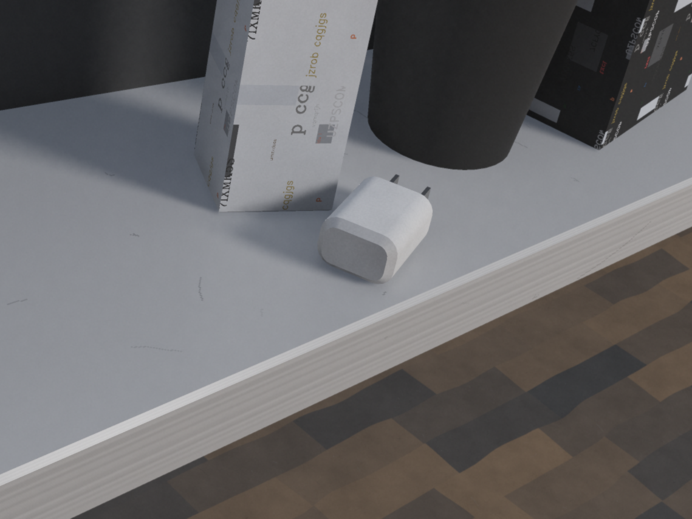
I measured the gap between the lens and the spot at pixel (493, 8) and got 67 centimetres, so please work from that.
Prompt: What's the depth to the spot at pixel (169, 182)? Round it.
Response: 67 centimetres.

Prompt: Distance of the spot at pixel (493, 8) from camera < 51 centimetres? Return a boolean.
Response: False

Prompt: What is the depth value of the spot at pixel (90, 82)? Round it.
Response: 72 centimetres.

